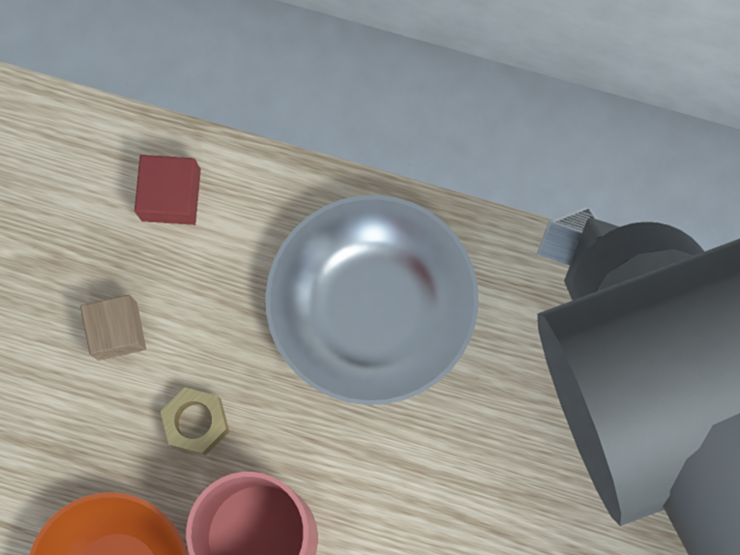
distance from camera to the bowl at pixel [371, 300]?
1193 millimetres
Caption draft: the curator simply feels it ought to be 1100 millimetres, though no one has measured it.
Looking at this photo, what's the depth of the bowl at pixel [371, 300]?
1193 millimetres
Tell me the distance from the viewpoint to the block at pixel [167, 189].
1180 millimetres
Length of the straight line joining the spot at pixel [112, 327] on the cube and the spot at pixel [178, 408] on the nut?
68 millimetres
